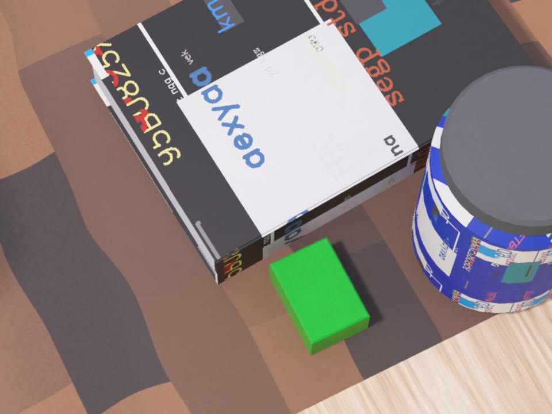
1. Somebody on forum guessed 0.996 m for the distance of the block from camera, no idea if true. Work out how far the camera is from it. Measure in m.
0.754 m
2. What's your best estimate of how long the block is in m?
0.046 m
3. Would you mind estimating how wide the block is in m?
0.032 m
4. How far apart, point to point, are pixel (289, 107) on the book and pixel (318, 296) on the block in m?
0.092 m
